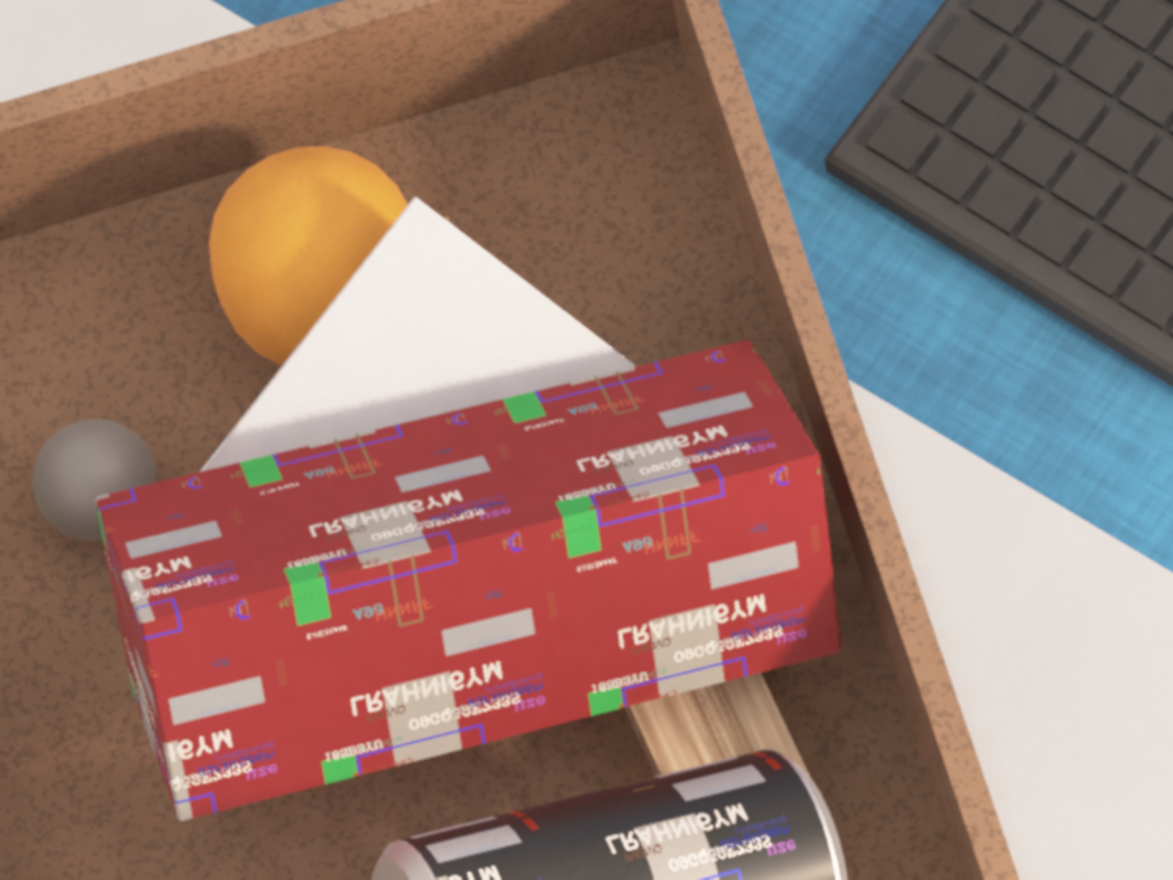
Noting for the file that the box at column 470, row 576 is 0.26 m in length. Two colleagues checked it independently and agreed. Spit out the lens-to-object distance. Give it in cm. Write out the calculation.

Real span = 26.0 cm (as stated)
Endpoints: (127, 661), (823, 487)
Span in the image = √((823 − 127)² + (661 − 487)²) = 717 px
Focal length ≈ 5360 px
Depth = focal length × real span ÷ span in the image = 5360 × 26.0 ÷ 717 = 194.4 cm
